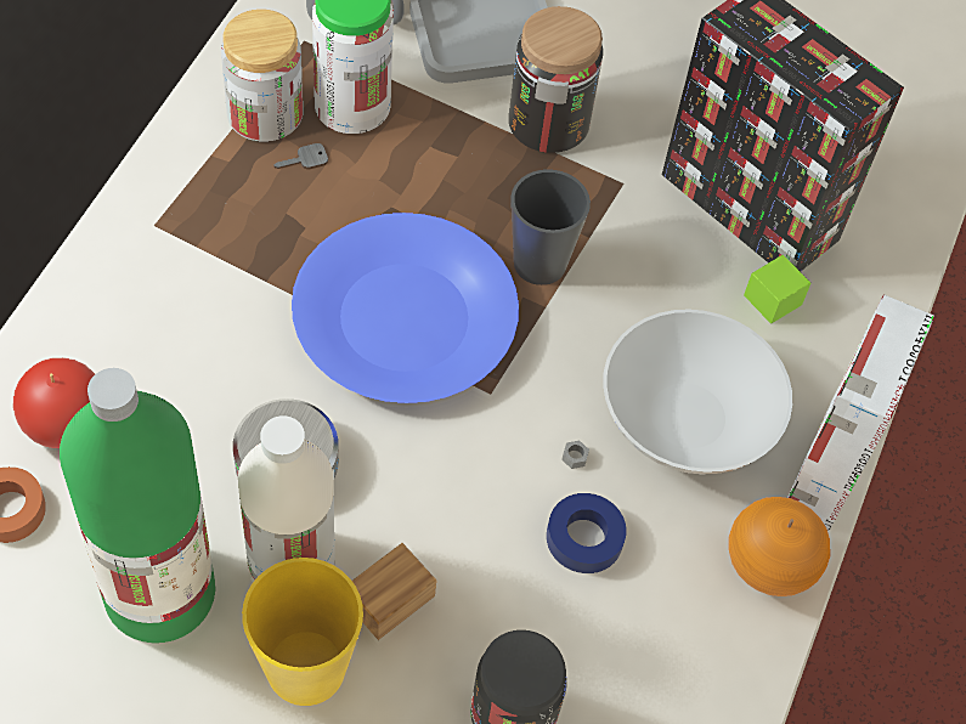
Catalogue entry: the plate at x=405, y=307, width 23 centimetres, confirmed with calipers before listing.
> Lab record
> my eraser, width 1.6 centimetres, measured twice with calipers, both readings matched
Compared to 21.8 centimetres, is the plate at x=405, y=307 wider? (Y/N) Y
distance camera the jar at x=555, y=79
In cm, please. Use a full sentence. Along the camera's viewing axis, the jar at x=555, y=79 is 172.2 centimetres out.
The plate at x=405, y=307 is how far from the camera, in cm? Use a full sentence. In camera coordinates, the plate at x=405, y=307 has a depth of 171.1 centimetres.
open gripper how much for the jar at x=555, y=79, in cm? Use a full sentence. The span of the jar at x=555, y=79 from edge to edge is 8.6 centimetres.
